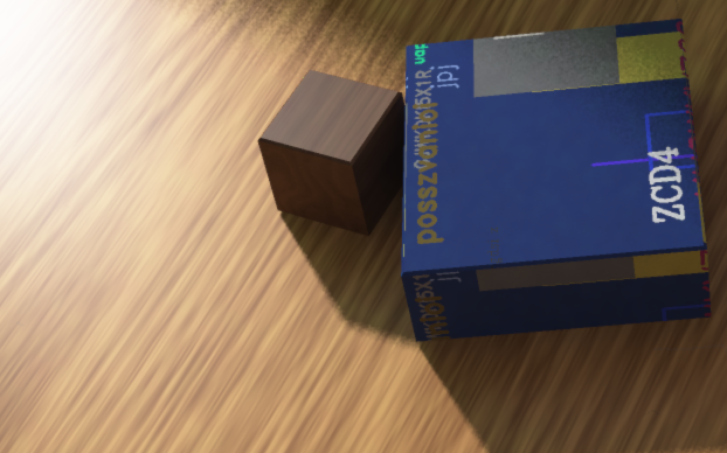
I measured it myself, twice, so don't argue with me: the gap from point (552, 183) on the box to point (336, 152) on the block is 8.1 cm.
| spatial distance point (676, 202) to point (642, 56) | 7.5 cm |
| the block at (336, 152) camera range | 74.4 cm |
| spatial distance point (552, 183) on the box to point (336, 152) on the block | 8.1 cm |
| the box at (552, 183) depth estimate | 71.9 cm |
